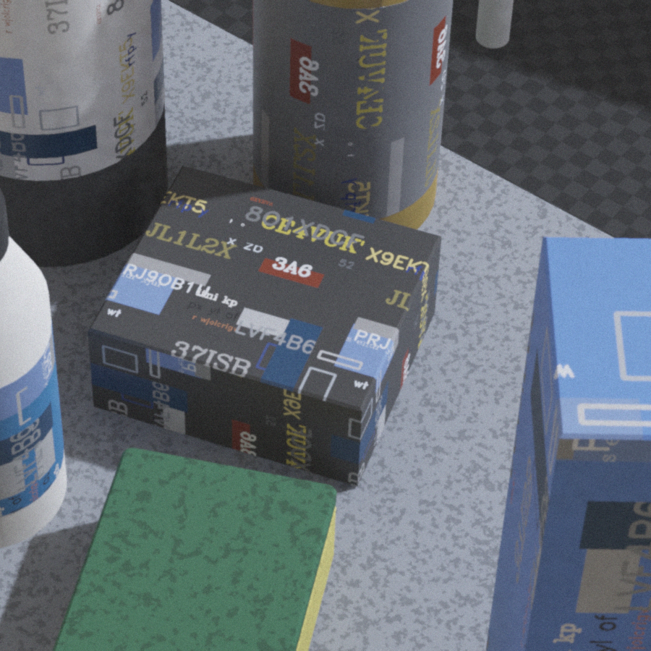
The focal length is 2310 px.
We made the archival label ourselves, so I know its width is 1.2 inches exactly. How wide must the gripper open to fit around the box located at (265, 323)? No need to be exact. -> about 4 inches
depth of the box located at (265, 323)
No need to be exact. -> about 27 inches
